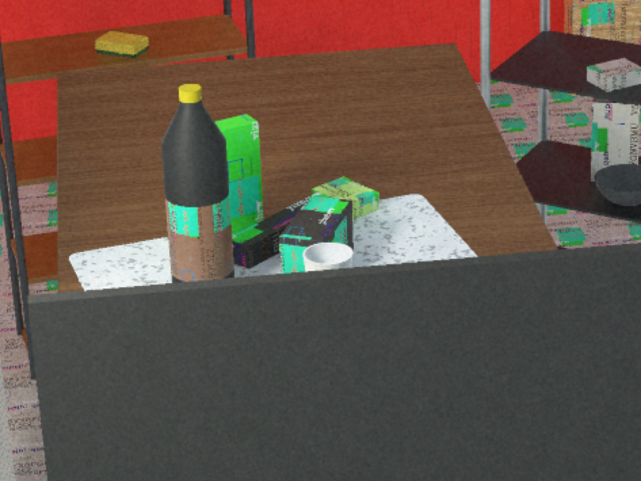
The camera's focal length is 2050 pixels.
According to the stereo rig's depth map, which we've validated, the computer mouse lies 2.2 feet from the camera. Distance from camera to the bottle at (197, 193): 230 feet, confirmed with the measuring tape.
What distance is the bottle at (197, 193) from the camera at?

That 230 feet doesn't fit this picture. I'd estimate 9.1 feet.

